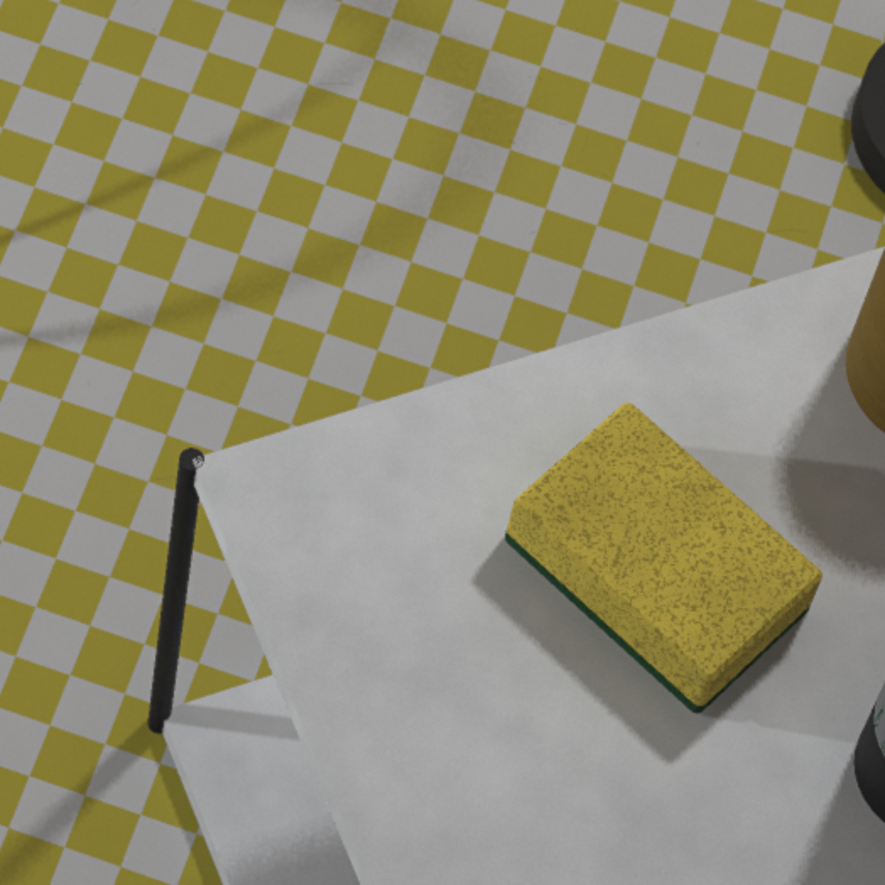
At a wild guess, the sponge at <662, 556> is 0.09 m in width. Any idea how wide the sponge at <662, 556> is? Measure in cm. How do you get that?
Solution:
Distance from the camera: about 163.0 cm
Edges: (598, 624), (723, 487)
Size in pixels = sqrt((723 - 598)^2 + (624 - 487)^2) = 185 px
Focal length: about 4200 px
Actual size = distance from the camera * size in pixels / focal length = 163.0 * 185 / 4200 = 7.2 cm
